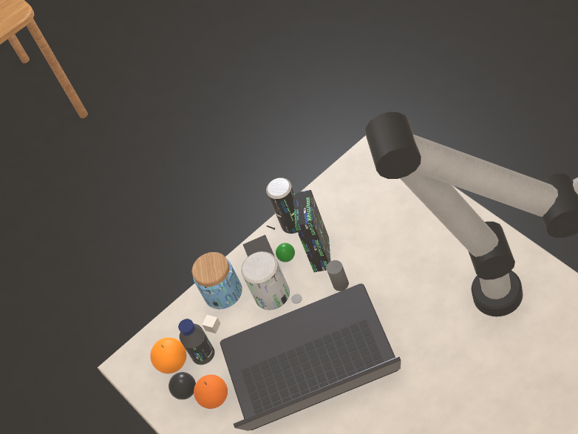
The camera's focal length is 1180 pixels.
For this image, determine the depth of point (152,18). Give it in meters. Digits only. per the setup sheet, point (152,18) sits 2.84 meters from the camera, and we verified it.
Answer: 2.84
